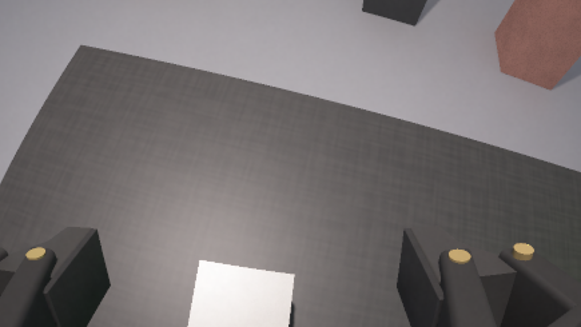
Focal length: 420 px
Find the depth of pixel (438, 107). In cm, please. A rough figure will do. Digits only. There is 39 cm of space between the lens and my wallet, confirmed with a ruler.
153
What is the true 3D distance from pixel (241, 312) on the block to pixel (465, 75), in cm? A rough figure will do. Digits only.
163
